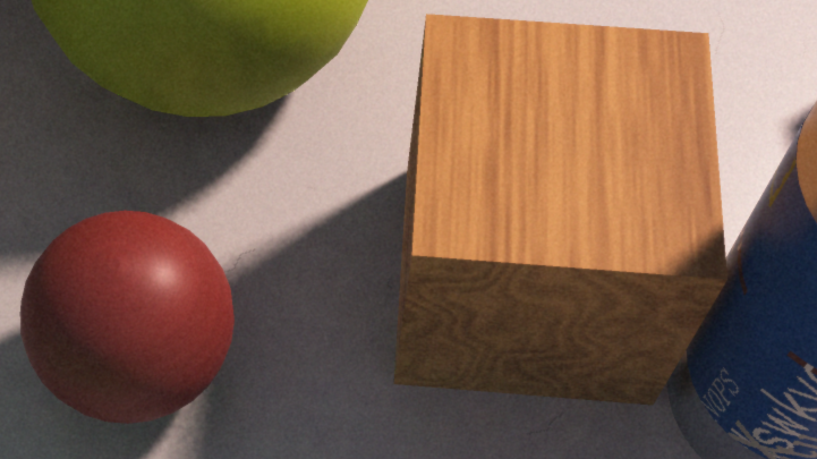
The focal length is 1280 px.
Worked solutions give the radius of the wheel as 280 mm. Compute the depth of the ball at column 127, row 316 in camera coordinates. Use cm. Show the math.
Real size ≈ 3.8 cm
Opposite edges: (20, 317), (233, 317)
Size in pixels = 233 - 20 = 213 px
Depth = focal length × real size / size in pixels = 1280 × 3.8 / 213 = 22.8 cm
